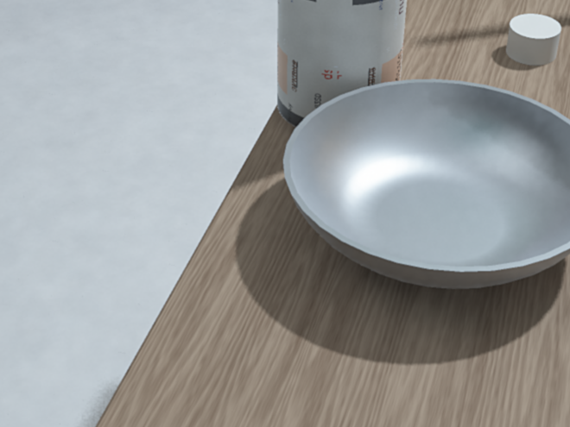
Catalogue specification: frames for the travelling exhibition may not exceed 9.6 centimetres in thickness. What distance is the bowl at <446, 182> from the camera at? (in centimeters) 55.6 centimetres
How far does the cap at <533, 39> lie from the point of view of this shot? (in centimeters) 64.3 centimetres
